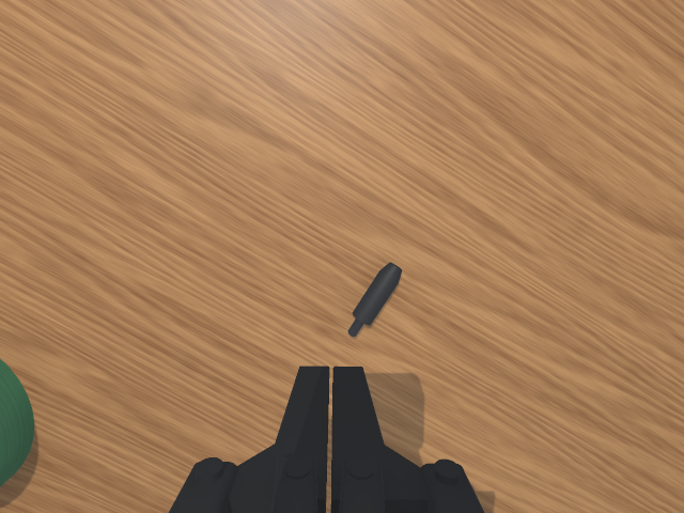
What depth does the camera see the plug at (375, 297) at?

204 mm

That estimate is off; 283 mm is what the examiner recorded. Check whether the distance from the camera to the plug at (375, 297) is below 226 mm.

nope

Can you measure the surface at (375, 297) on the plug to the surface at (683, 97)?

264 mm

